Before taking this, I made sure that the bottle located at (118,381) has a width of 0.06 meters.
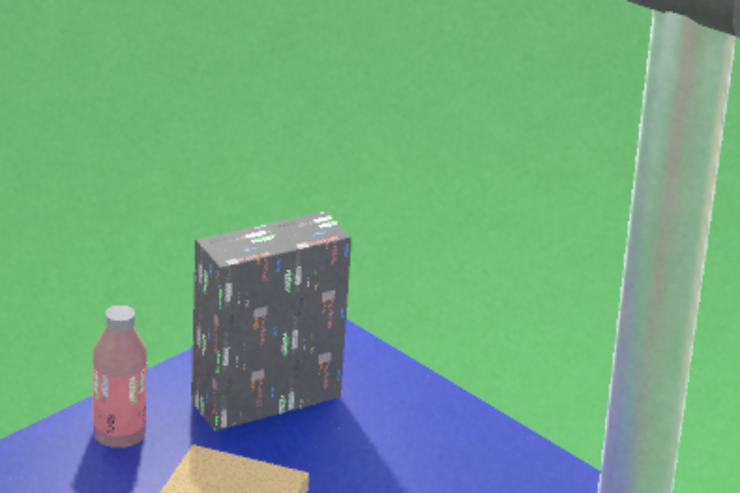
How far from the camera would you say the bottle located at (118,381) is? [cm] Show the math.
Actual span = 6.0 cm (your figure)
Opposite edges: (94, 376), (145, 376)
Apparent span = 145 − 94 = 51 px
Focal length ≈ 2280 px
Distance = focal length × actual span ÷ apparent span = 2280 × 6.0 ÷ 51 = 268.2 cm
